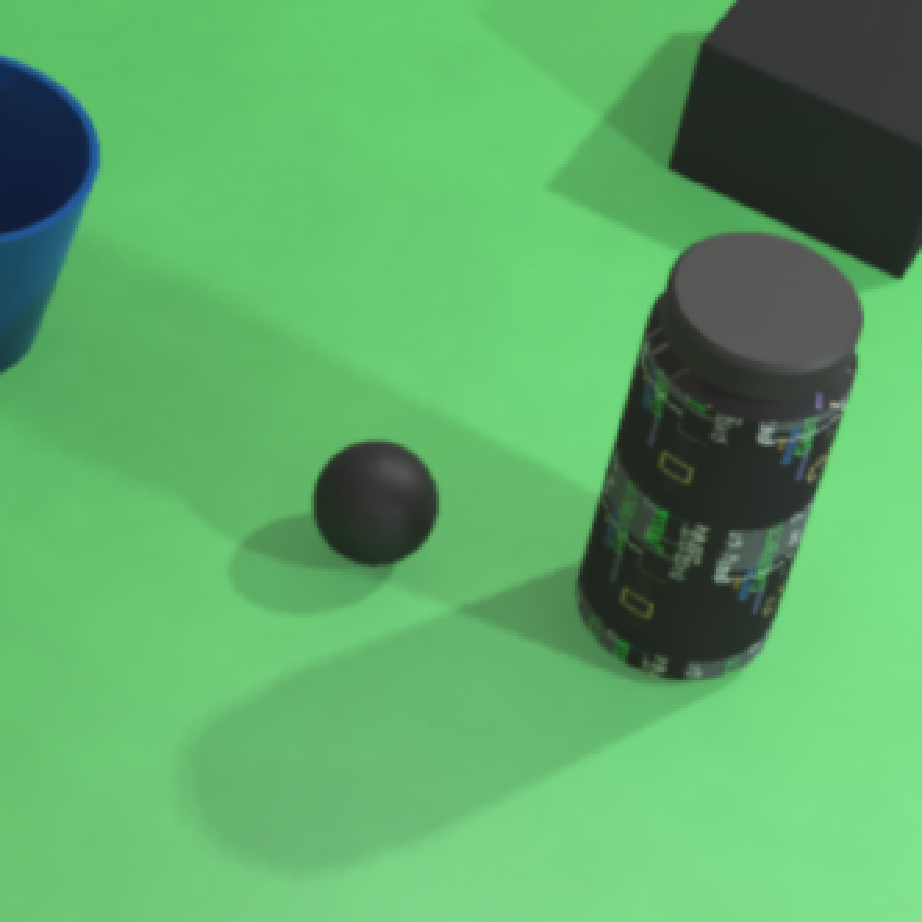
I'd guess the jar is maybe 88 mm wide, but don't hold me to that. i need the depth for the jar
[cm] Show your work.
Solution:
Real size ~ 6.2 cm
Endpoints: (621, 423), (816, 488)
Size in the image = sqrt((816 - 621)**2 + (488 - 423)**2) = 206 px
Focal length ~ 3600 px
Depth = focal length * real size / size in the image = 3600 * 6.2 / 206 = 108.3 cm
